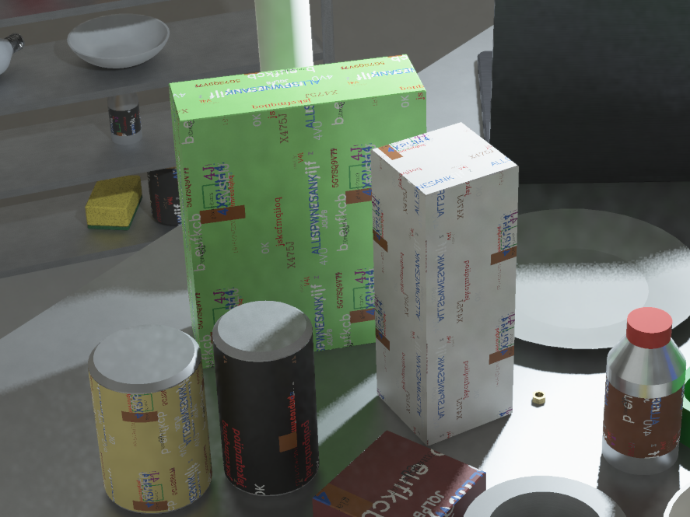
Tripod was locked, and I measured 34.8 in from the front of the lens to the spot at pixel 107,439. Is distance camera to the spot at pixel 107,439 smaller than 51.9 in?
Yes
